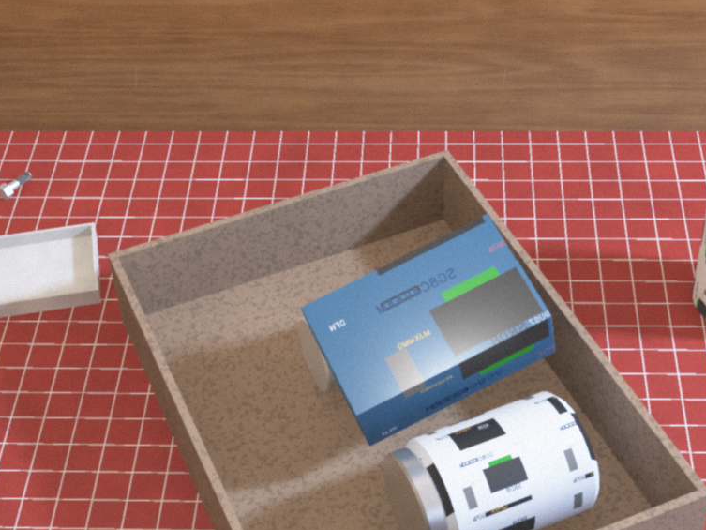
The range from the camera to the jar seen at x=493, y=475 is 38 in.
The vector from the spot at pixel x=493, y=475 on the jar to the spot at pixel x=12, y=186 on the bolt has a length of 22.8 in.
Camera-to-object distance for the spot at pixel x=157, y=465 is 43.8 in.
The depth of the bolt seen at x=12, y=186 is 53 in.
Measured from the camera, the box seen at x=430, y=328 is 40.5 in away.
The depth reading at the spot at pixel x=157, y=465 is 43.8 in.
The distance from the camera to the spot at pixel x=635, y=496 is 42.1 in.
